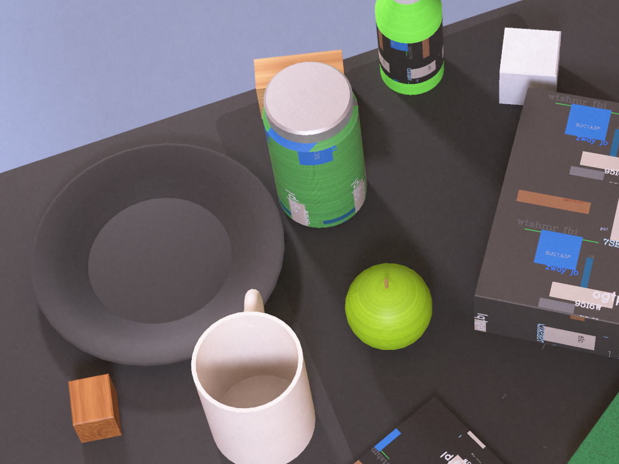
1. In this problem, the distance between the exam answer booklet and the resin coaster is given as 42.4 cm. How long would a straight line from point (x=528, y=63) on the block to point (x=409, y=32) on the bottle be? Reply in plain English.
In the real scene, point (x=528, y=63) on the block and point (x=409, y=32) on the bottle are separated by 9.9 cm, point to point.
